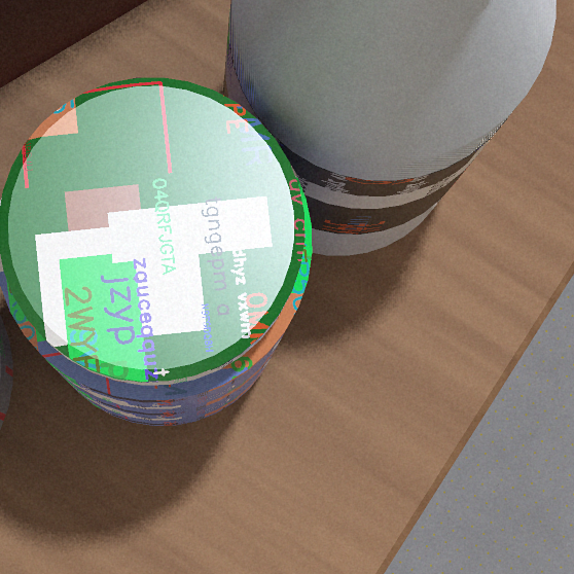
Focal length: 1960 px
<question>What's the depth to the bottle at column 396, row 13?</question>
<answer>about 12.4 inches</answer>
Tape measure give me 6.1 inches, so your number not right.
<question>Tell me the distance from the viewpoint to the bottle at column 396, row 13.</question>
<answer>6.1 inches</answer>
